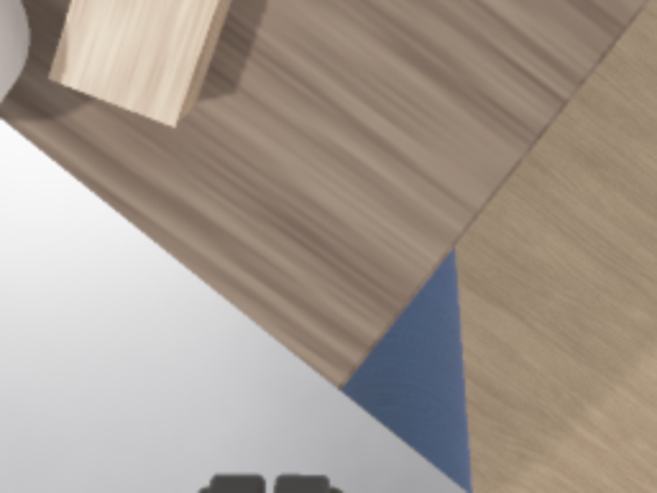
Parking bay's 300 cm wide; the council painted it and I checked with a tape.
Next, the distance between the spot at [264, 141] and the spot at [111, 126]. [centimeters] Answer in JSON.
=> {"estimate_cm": 5.4}
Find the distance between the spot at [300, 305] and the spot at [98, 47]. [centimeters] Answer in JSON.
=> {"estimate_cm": 12.2}
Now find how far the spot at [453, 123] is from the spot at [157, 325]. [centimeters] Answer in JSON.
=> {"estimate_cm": 13.2}
